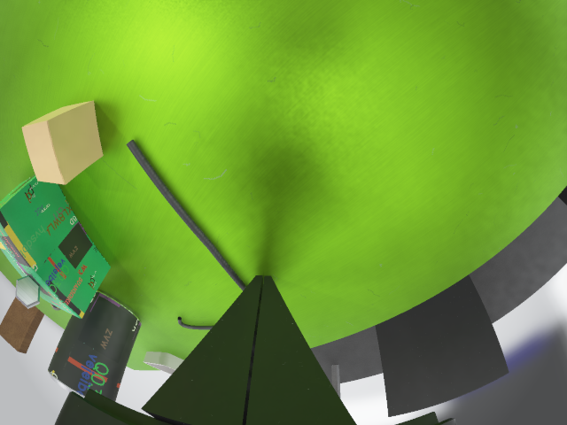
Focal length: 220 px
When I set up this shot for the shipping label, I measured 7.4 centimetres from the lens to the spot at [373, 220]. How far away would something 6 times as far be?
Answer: That comes to 44.4 centimetres.
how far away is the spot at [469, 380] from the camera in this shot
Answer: The scene depth at the spot at [469, 380] is 45 centimetres.
